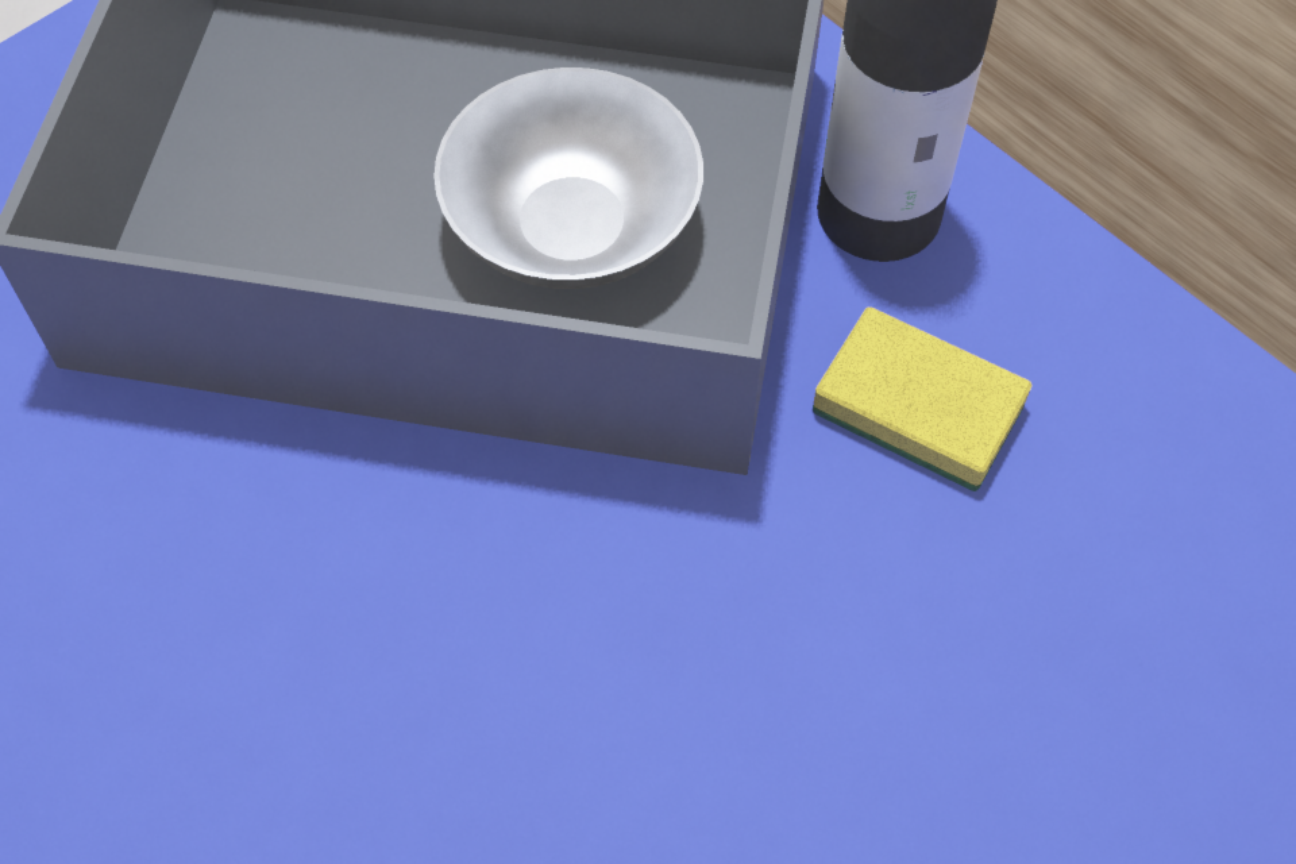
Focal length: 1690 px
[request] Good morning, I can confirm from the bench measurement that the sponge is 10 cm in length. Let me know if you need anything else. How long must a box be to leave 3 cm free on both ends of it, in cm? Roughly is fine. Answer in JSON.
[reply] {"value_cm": 16}
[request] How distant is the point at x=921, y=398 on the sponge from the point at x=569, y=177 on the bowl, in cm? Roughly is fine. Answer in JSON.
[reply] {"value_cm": 25}
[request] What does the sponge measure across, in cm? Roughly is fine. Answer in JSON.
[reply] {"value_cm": 7}
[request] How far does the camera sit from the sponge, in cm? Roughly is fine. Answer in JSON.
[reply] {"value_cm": 90}
